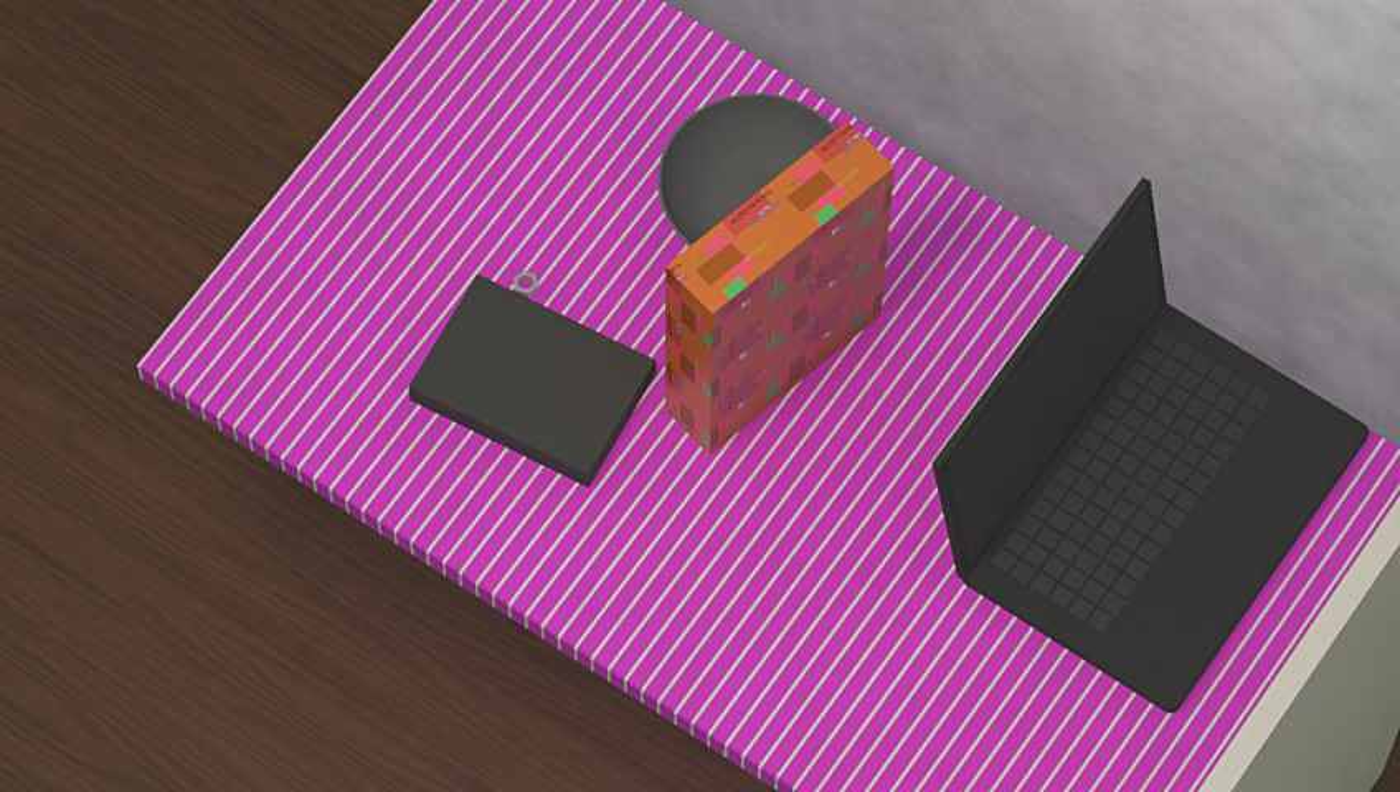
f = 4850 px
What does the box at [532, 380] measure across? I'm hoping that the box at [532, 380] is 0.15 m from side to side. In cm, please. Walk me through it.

Distance ≈ 408.8 cm
Edges: (441, 335), (625, 425)
Size in the image = sqrt((625 - 441)^2 + (425 - 335)^2) = 205 px
Real size = distance * size in the image / focal length = 408.8 * 205 / 4850 = 17.3 cm
